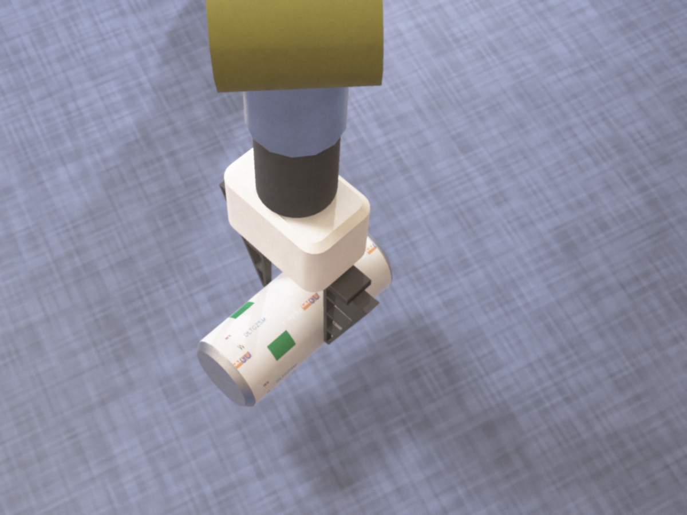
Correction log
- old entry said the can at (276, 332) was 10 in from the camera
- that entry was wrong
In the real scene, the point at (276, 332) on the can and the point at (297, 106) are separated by 9 in, point to point.
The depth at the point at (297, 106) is 18 in.
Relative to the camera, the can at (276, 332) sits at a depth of 26 in.
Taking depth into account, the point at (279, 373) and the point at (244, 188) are 6 in apart.
